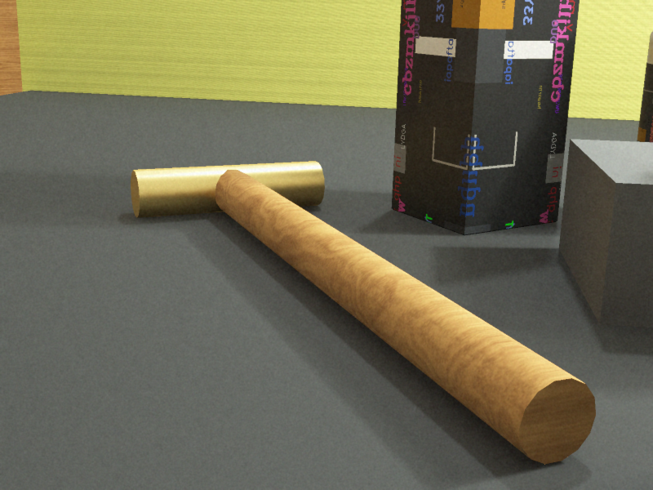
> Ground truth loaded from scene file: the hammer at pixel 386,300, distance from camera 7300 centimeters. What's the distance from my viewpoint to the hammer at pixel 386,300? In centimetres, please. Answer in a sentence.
It looks closer to 30.1 centimeters, so I'd double-check that 7300 centimeters.
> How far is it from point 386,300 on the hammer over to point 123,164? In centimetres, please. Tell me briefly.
Approximately 39.1 centimeters.
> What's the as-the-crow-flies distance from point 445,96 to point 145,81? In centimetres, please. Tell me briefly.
approx 70.1 centimeters
